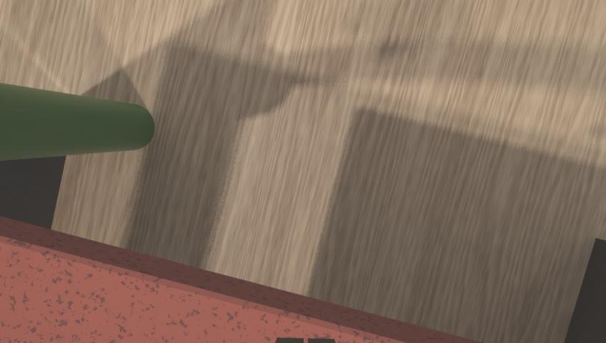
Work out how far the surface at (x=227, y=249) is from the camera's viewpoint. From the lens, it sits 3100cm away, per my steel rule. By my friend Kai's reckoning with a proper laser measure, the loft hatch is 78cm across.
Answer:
3100cm can't be right. It looks like about 100.1cm.
